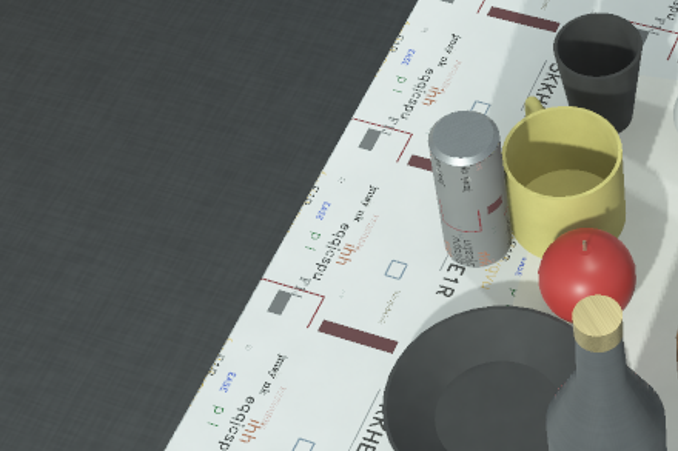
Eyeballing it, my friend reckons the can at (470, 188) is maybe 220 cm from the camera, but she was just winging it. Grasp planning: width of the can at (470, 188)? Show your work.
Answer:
Depth ≈ 169.1 cm
Opposite edges: (436, 193), (505, 184)
Apparent span = √((505 - 436)² + (193 - 184)²) = 70 px
Focal length ≈ 2270 px
Real span = depth · apparent span / focal length = 169.1 · 70 / 2270 = 5.2 cm
